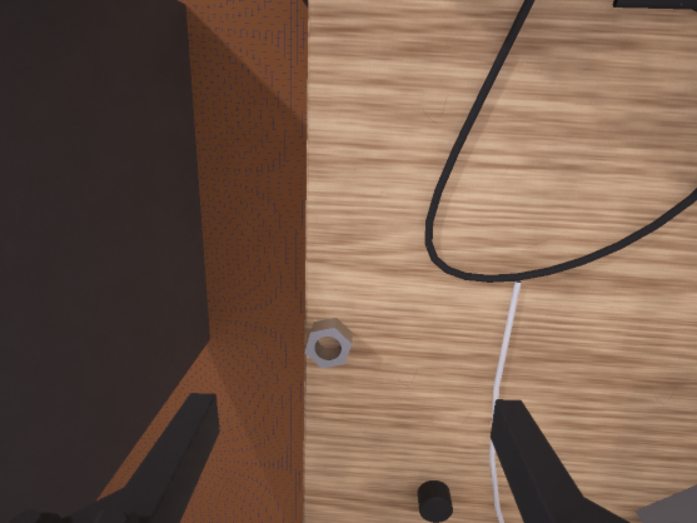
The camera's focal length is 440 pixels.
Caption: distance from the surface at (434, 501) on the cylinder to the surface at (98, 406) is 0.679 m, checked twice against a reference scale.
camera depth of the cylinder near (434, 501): 0.467 m
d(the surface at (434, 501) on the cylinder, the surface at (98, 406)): 0.679 m
